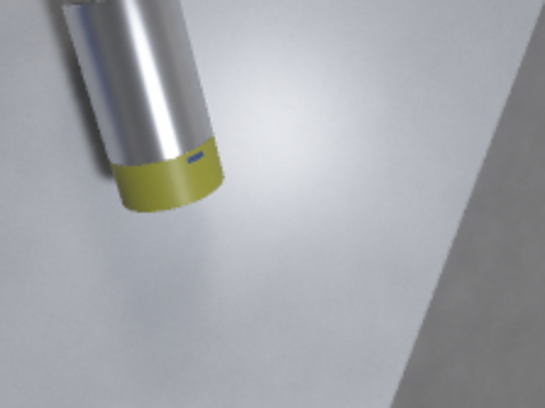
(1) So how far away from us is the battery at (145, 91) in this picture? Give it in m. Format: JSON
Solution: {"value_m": 0.194}
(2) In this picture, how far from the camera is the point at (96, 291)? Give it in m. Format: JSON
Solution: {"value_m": 0.235}
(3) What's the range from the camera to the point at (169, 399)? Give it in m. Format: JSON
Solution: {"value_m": 0.251}
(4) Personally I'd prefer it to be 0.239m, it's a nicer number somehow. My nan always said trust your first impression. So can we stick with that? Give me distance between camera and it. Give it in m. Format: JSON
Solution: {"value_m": 0.251}
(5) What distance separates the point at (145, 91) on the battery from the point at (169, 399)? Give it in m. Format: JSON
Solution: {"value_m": 0.099}
